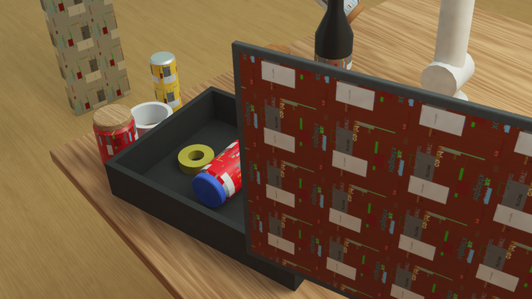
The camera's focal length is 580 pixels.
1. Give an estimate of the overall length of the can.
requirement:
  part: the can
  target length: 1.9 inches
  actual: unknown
The overall length of the can works out to 4.6 inches.
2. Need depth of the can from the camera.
The depth of the can is 47.4 inches.
